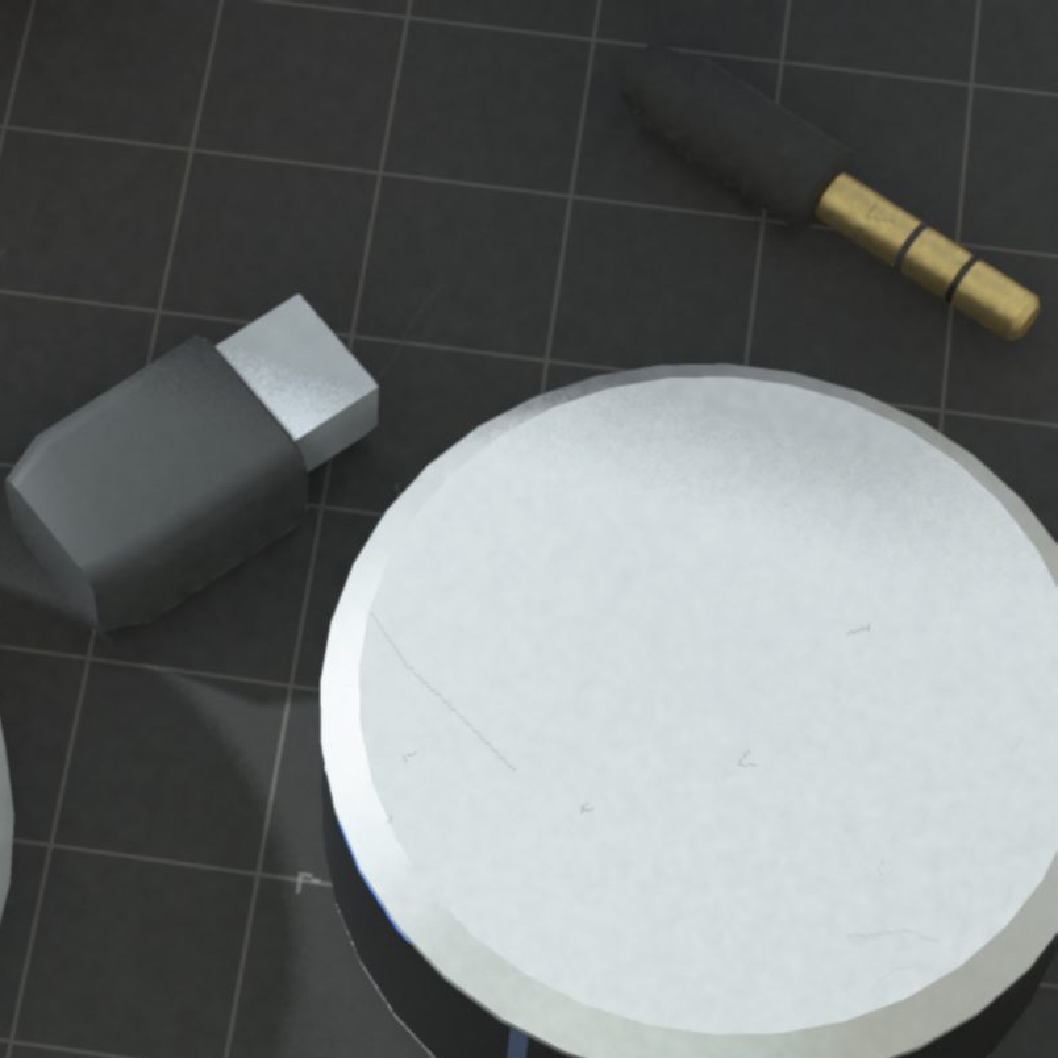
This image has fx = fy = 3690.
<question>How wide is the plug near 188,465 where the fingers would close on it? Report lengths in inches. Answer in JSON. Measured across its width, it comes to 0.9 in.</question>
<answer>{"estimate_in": 0.9}</answer>
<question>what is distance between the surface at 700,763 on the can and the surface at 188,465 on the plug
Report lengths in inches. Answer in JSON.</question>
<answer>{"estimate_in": 2.6}</answer>
